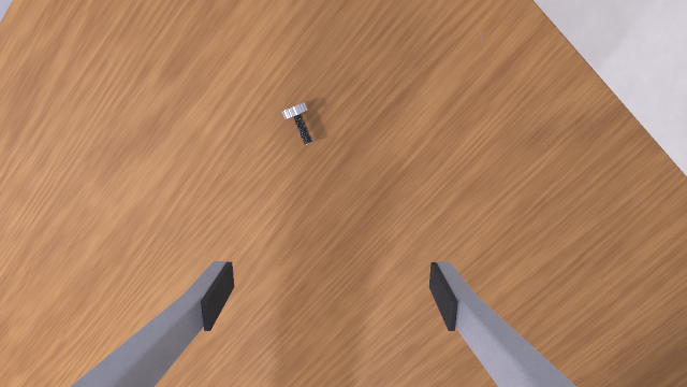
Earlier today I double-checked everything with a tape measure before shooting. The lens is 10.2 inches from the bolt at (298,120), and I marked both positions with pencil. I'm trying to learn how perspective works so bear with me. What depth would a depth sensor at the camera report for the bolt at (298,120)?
10.2 inches.
